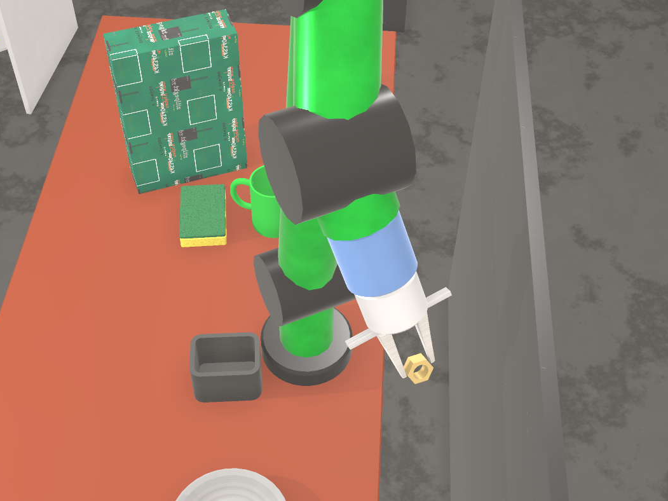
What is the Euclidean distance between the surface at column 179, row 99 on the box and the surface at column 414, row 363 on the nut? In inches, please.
Looks like 27.8 inches.
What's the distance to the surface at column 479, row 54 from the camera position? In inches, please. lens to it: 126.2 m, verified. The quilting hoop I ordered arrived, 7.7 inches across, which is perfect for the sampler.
I think there's been a mix-up: it looks like 126.2 inches, not 126.2 m.
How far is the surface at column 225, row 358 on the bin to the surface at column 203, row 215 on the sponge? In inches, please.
It's about 10.6 inches.
